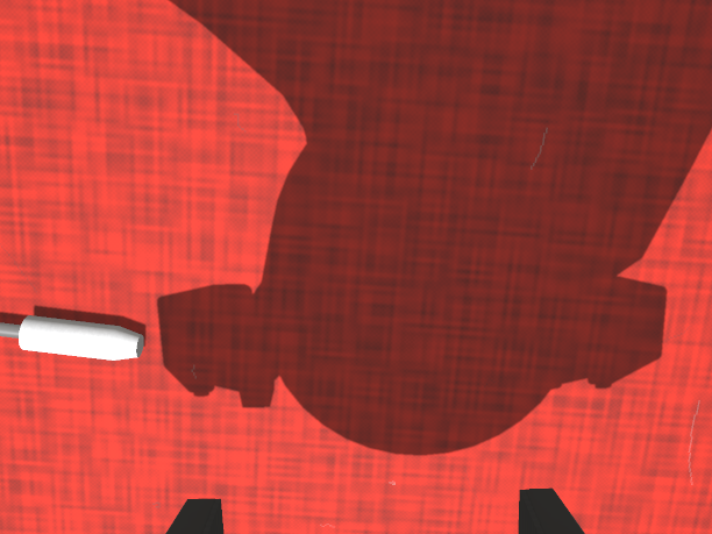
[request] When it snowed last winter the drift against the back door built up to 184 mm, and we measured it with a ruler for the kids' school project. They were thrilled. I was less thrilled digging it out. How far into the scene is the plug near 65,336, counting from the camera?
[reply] about 195 mm
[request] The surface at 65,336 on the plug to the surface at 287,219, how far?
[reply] about 73 mm
